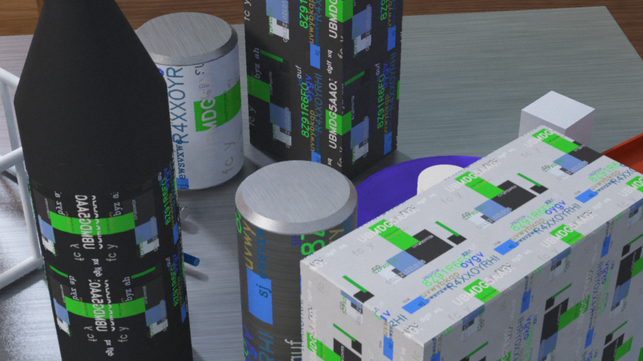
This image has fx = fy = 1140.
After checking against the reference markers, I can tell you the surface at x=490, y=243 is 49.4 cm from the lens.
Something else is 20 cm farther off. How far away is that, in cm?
69.4 cm

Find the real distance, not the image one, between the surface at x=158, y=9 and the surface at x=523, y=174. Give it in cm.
277.9 cm

